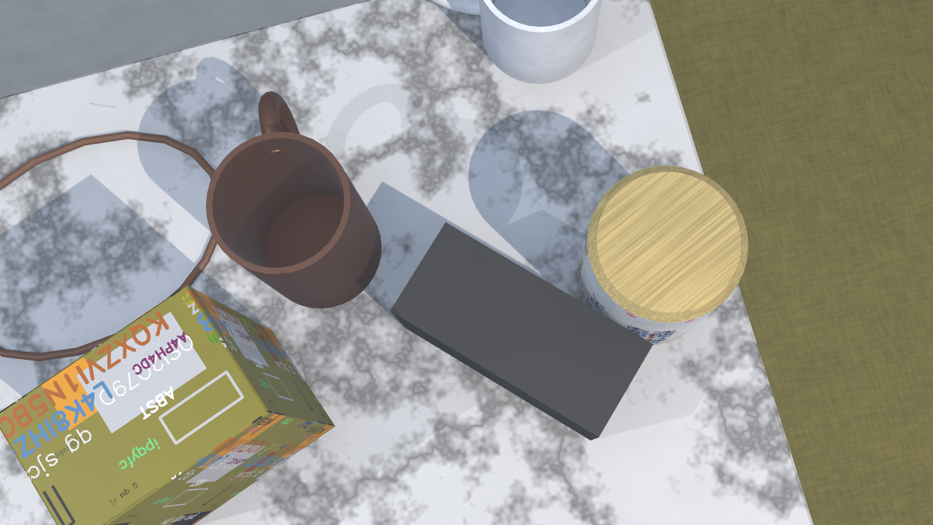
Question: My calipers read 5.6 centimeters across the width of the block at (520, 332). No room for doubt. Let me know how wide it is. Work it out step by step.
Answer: Real span = 5.6 cm (as stated)
So the width is 5.6 cm.
